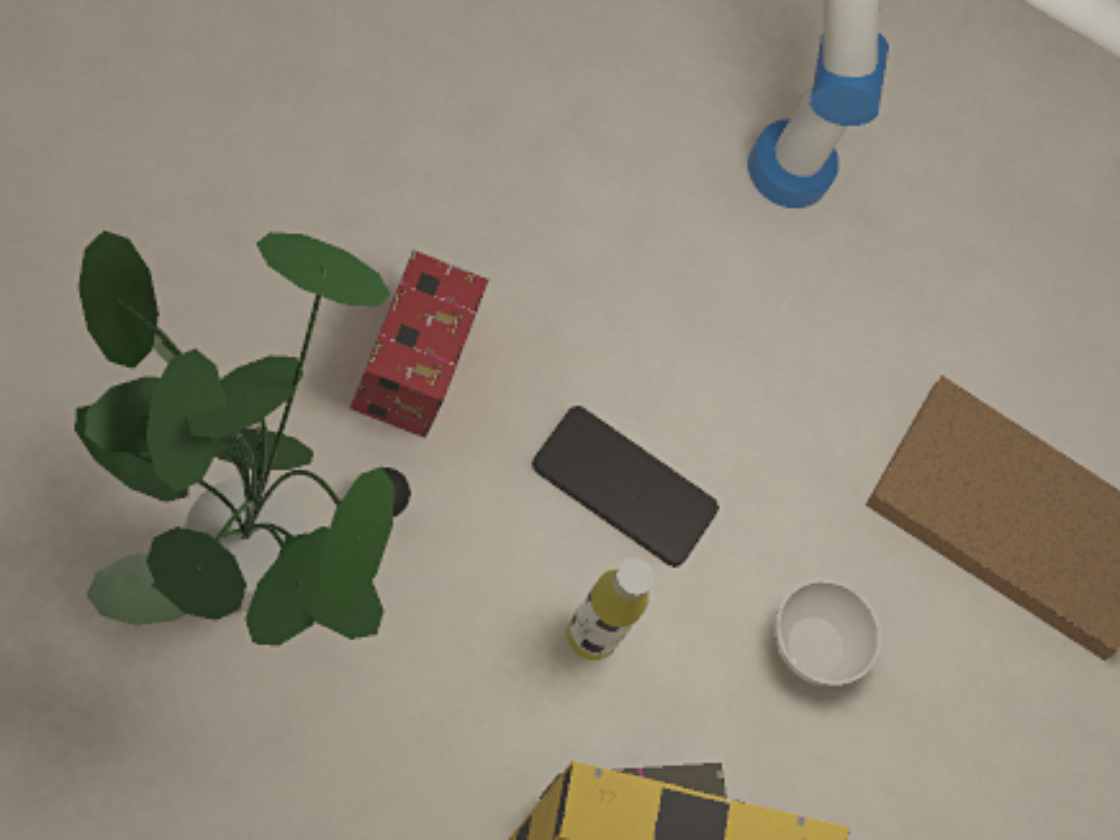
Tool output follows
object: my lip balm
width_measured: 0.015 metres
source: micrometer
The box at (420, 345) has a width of 0.07 metres.
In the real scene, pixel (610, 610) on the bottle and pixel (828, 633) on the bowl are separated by 0.24 metres, point to point.
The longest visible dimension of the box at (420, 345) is 0.14 metres.
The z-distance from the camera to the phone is 2.16 metres.
